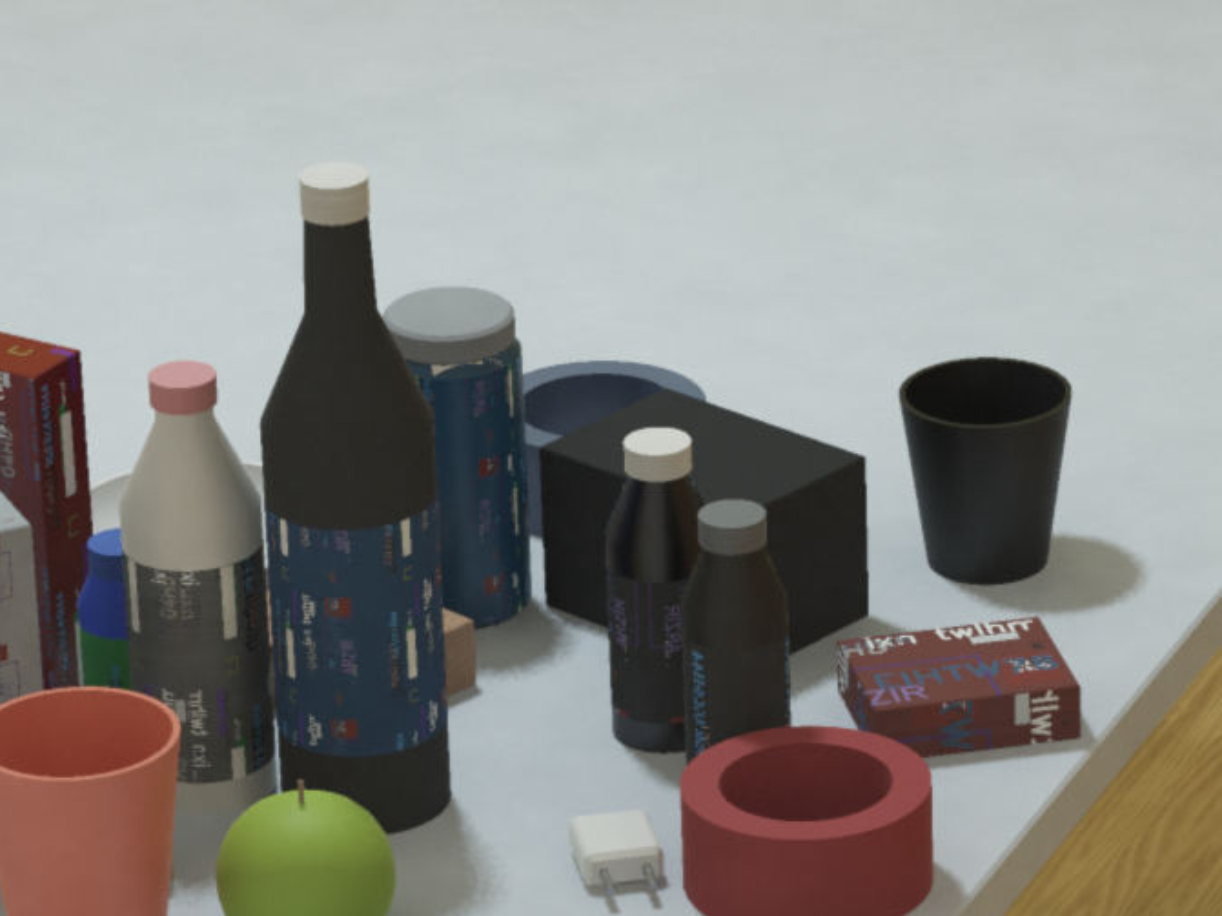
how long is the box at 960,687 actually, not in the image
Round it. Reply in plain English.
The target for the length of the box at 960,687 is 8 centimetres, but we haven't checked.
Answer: The overall length of the box at 960,687 works out to 10 centimetres.
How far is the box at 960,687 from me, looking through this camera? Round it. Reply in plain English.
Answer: The depth at the box at 960,687 is 354 centimetres.
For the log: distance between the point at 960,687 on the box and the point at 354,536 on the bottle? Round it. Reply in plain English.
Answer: Going straight from the point at 960,687 on the box to the point at 354,536 on the bottle covers 30 centimetres.
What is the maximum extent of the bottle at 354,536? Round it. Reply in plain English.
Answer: Along its longest axis, the bottle at 354,536 measures 30 centimetres.
